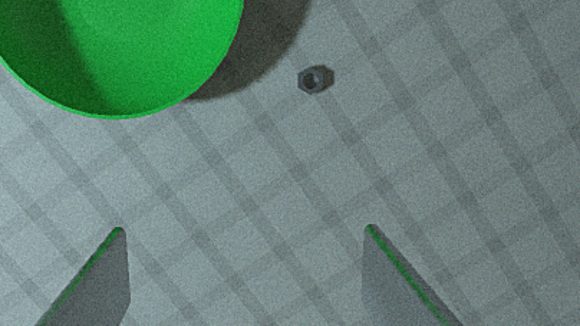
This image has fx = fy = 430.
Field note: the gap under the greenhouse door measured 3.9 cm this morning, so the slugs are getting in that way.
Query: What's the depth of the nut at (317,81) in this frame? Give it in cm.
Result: 34.7 cm
